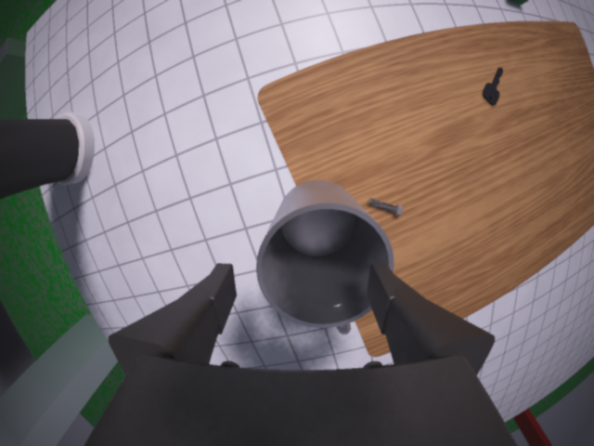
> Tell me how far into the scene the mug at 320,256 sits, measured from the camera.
0.248 meters
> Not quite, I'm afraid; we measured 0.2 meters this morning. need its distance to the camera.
0.2 meters
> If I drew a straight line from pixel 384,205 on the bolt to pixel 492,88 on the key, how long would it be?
0.149 meters
